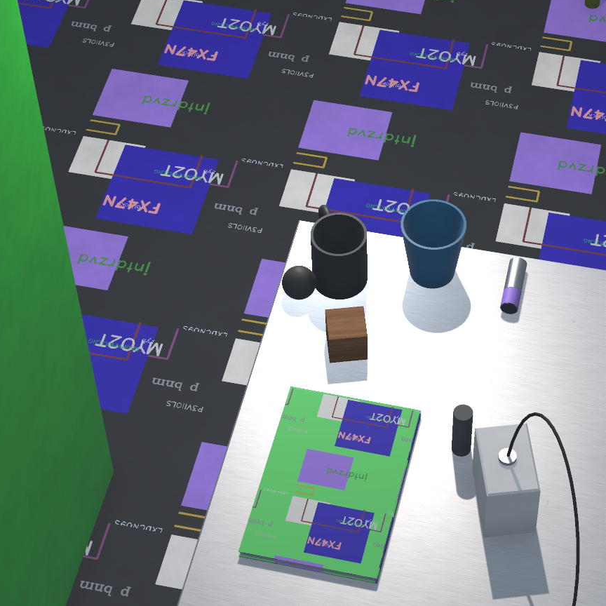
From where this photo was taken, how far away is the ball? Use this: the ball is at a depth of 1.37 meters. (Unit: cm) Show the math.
Distance from the camera ≈ 137.0 cm, as given
Answer: 137.0 cm
